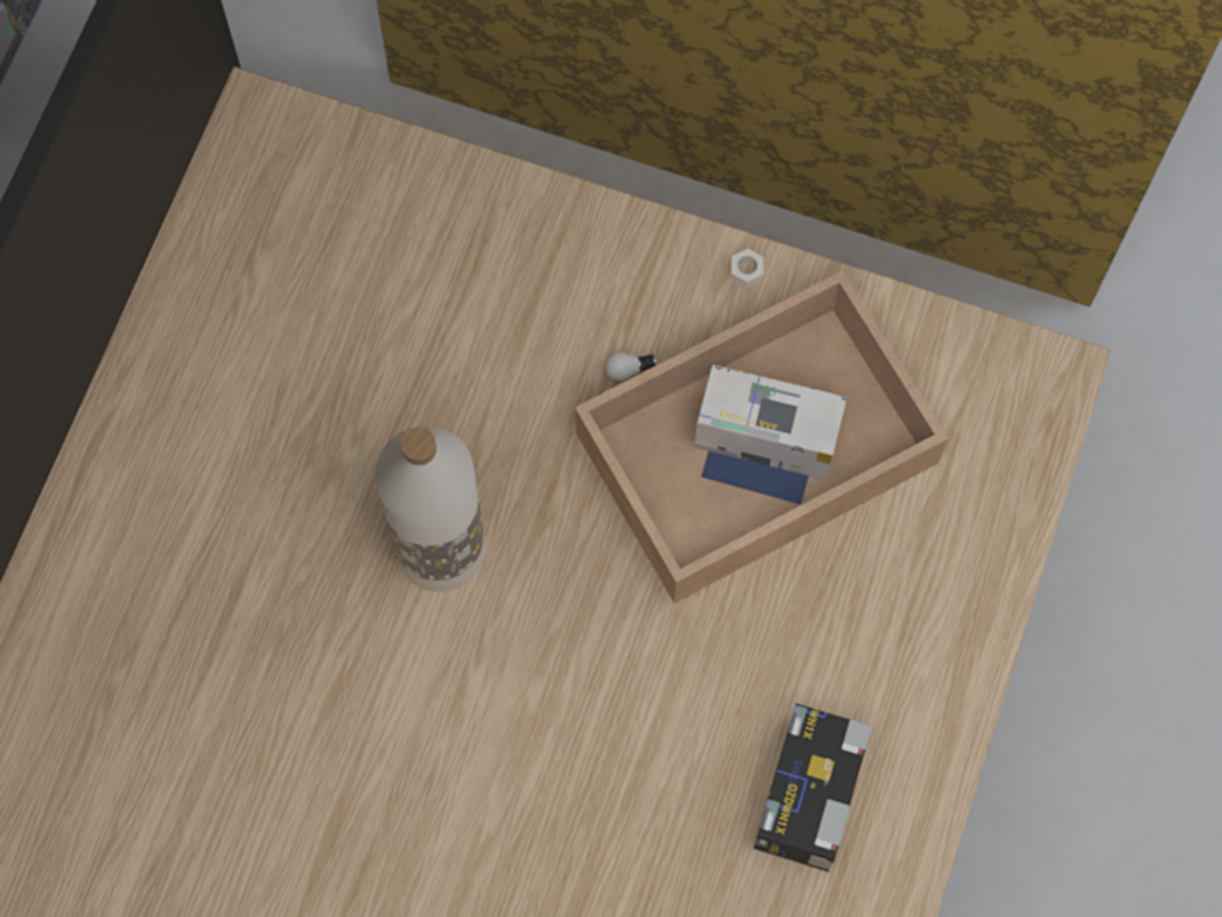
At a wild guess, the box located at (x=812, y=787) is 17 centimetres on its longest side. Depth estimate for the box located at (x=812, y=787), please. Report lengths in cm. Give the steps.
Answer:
Physical span ≈ 13.9 cm
Opposite edges: (792, 860), (834, 714)
Apparent span = √((834 - 792)² + (860 - 714)²) = 152 px
Focal length ≈ 2460 px
Distance = focal length × physical span / apparent span = 2460 × 13.9 / 152 = 225.0 cm
